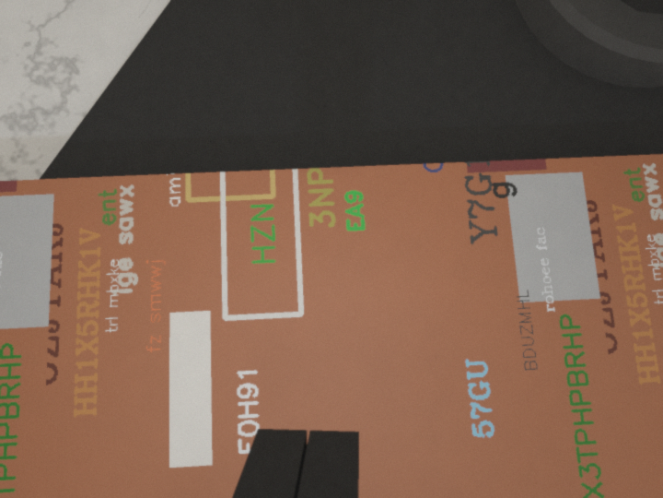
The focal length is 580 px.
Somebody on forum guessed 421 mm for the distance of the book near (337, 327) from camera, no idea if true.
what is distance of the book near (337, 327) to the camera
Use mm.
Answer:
178 mm
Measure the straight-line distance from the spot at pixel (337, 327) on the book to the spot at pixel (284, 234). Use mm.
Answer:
33 mm
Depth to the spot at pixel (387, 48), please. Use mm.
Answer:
208 mm
